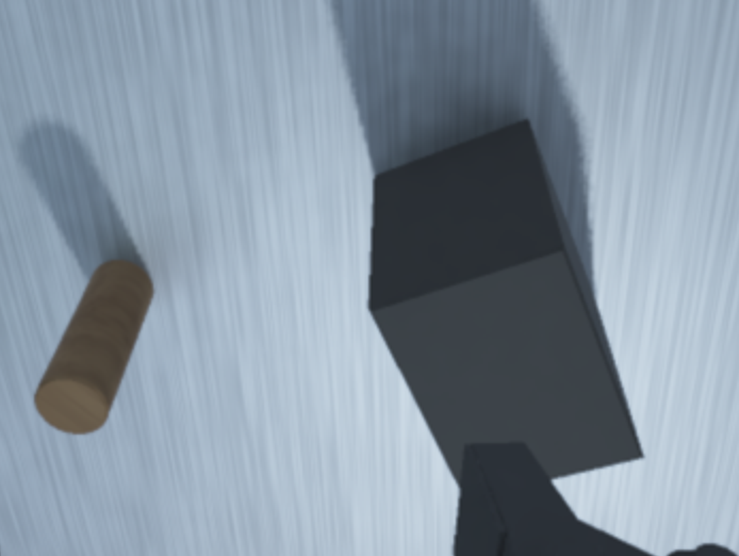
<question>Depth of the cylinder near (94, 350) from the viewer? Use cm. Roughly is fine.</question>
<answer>Somewhere near 25 cm.</answer>
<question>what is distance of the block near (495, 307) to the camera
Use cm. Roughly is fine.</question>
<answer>21 cm from the camera.</answer>
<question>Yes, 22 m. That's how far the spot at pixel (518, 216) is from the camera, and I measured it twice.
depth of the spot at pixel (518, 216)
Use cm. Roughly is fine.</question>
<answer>It looks closer to 22 cm, so I'd double-check that 22 m.</answer>
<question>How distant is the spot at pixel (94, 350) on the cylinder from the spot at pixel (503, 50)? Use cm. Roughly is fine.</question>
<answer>Straight line: 13 cm.</answer>
